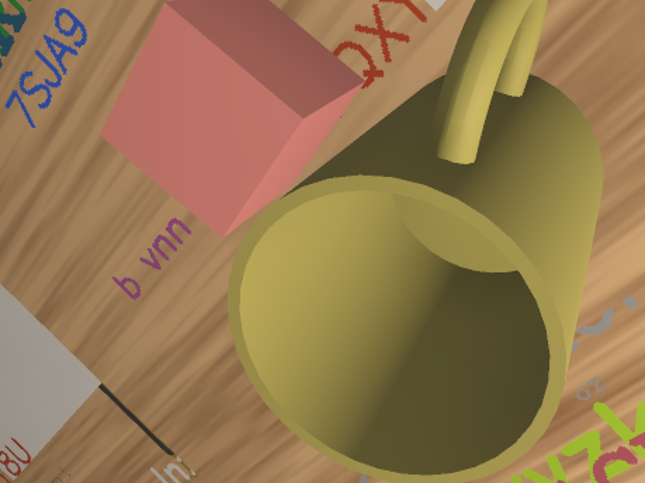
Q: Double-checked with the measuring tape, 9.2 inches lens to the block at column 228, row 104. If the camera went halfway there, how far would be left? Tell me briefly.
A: It works out to 4.6 inches.
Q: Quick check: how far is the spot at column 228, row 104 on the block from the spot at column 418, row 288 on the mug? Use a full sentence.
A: Going straight from the spot at column 228, row 104 on the block to the spot at column 418, row 288 on the mug covers 3.6 inches.
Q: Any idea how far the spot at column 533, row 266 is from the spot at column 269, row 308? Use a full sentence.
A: The vector from the spot at column 533, row 266 to the spot at column 269, row 308 has a length of 3 inches.
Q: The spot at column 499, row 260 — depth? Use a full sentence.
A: The distance from the camera to the spot at column 499, row 260 is 10.8 inches.
